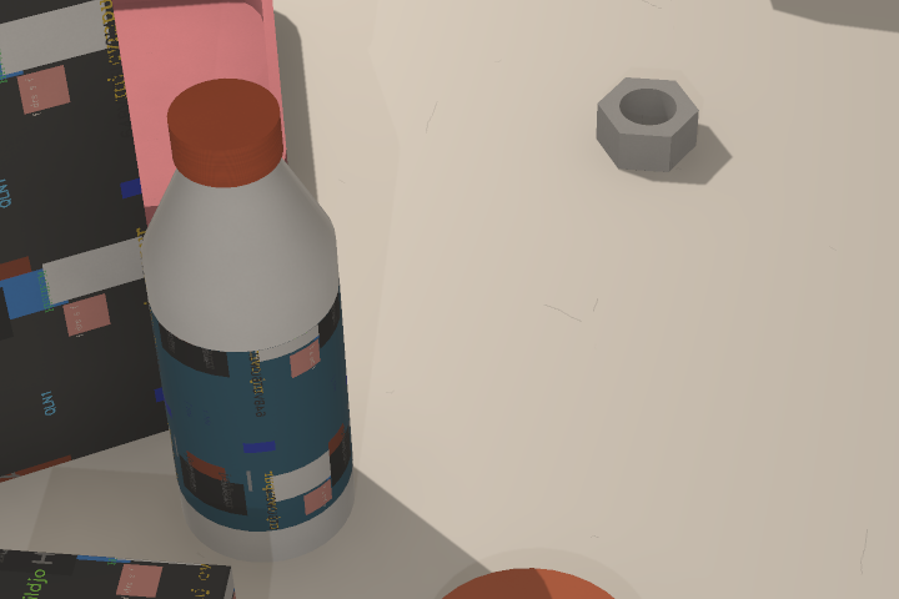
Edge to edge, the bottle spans 5.3 cm.
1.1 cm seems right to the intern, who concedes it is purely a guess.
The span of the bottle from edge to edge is 5.3 cm.
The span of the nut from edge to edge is 3.6 cm.
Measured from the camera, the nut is 84.8 cm away.
